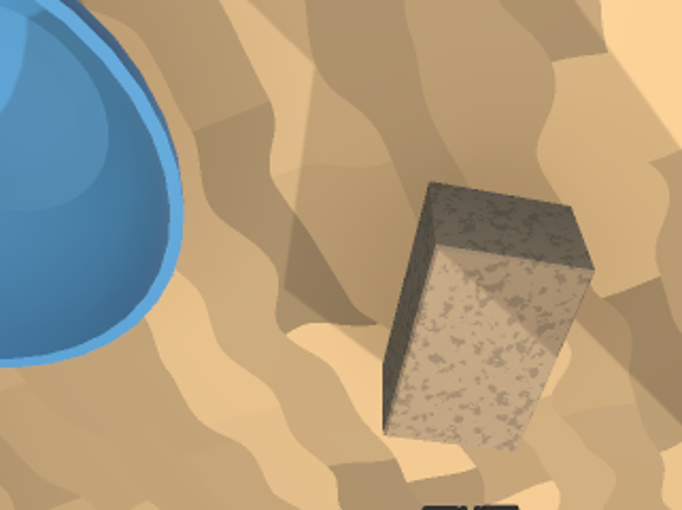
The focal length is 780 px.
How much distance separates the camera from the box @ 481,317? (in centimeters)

19.8cm

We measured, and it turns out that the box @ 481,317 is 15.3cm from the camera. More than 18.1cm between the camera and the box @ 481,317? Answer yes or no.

No

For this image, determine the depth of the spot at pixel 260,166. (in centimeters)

16.5cm

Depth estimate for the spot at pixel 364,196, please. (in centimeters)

16.8cm

